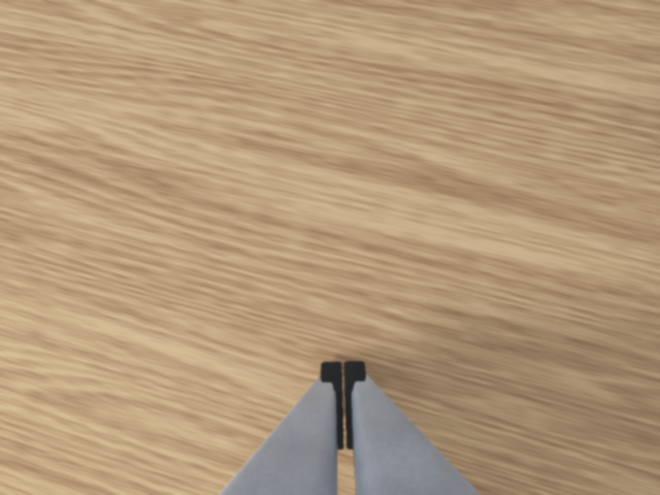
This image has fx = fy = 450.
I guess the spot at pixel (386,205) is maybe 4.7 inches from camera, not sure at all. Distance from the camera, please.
6.6 inches

